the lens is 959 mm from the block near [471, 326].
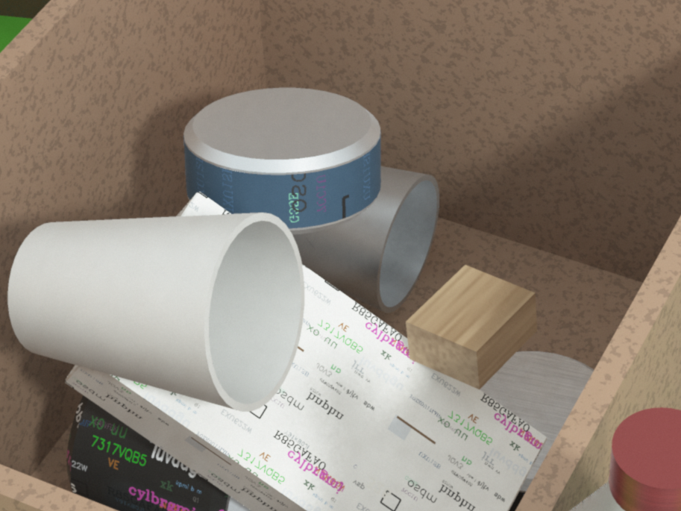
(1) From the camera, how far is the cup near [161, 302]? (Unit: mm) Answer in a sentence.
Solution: In camera coordinates, the cup near [161, 302] has a depth of 850 mm.
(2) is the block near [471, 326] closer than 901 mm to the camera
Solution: Nope.
